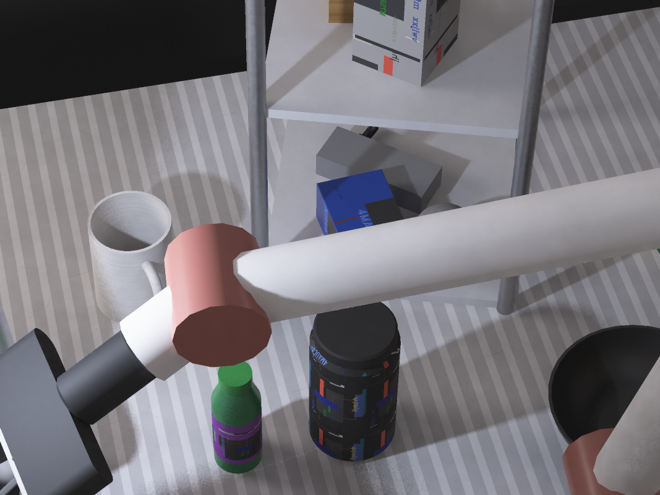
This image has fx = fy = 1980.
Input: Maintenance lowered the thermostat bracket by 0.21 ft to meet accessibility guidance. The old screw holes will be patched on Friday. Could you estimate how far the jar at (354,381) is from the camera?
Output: 5.6 ft
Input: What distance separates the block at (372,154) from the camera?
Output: 6.6 ft
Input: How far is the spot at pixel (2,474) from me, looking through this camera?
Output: 5.6 ft
